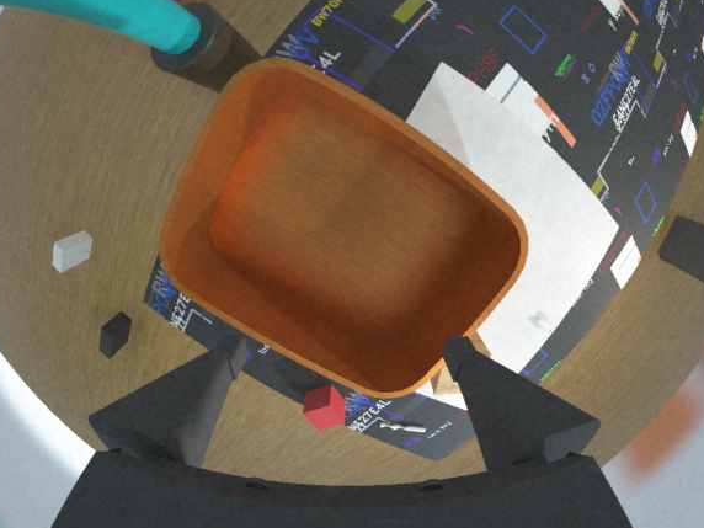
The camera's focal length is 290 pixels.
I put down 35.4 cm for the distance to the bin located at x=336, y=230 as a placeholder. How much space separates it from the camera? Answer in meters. 0.294 metres
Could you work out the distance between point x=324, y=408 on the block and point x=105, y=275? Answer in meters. 1.727 metres
